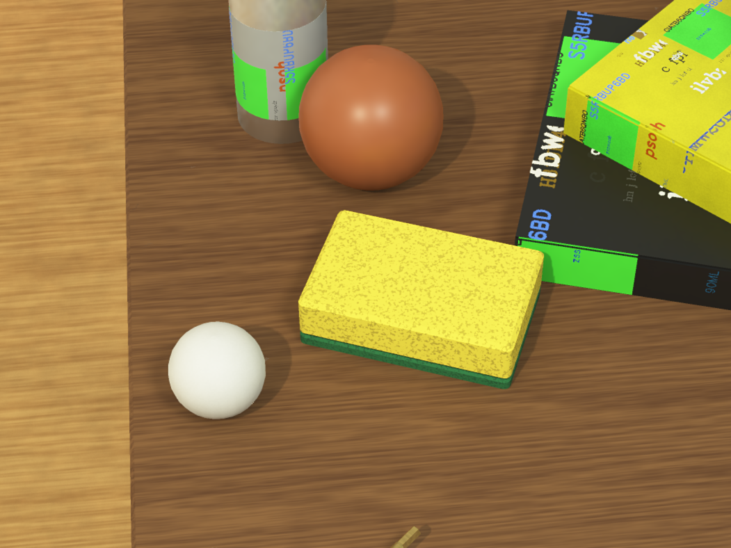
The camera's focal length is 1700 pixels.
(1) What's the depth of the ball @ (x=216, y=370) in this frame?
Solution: Around 67.5 cm.
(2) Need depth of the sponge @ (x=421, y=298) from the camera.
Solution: Around 71.2 cm.
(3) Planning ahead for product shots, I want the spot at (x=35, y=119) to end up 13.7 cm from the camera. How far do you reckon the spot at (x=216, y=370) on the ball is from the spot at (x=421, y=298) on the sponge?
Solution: Around 9.5 cm.
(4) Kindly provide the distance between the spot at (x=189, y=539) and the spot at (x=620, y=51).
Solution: Around 30.4 cm.
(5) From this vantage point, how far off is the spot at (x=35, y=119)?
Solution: Around 207.4 cm.
